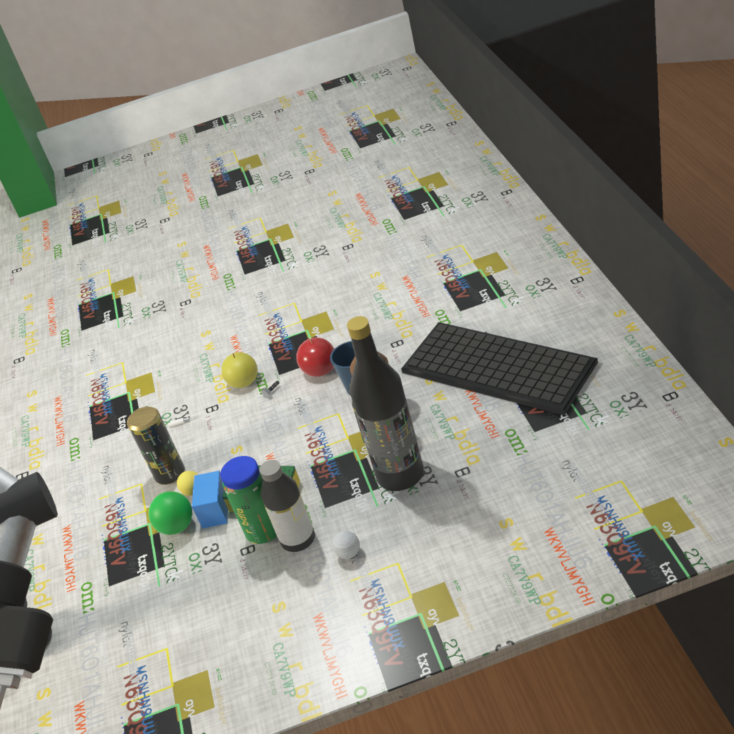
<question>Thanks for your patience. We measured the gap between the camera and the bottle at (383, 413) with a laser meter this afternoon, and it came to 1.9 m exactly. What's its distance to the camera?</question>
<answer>Depth: 1.9 m.</answer>
